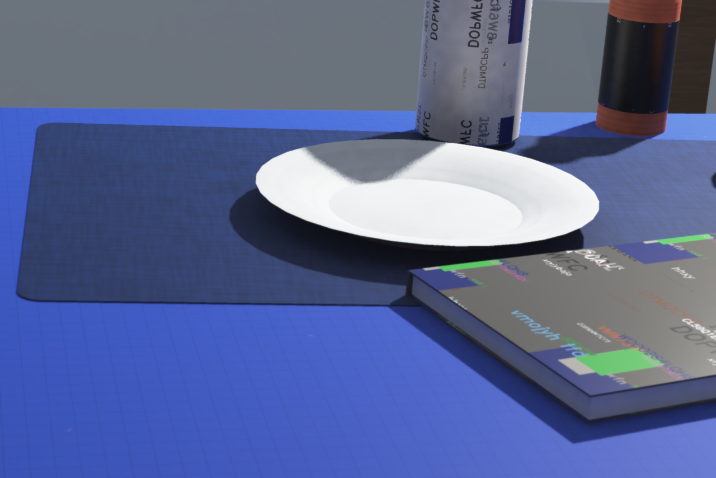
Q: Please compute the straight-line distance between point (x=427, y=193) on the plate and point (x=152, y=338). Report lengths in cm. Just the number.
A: 25.6
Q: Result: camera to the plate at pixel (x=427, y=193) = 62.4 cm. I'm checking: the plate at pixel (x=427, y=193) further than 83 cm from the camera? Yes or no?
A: No.
